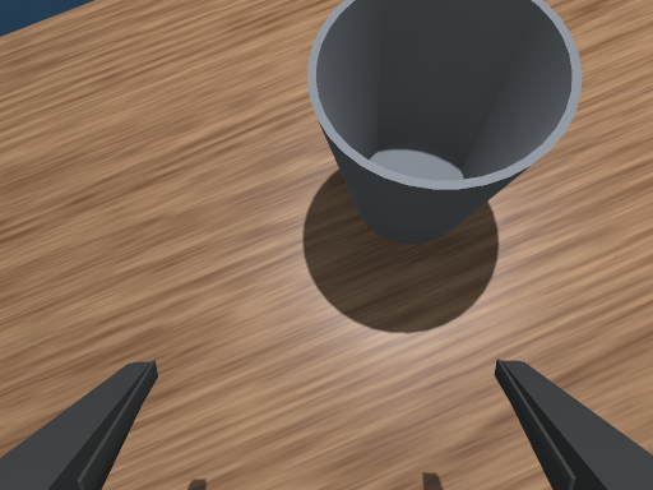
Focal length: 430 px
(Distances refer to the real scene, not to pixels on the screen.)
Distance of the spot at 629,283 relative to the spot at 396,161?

132 mm

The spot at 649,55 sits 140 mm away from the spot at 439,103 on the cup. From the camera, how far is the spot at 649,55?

244 mm

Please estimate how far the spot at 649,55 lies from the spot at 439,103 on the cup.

140 mm

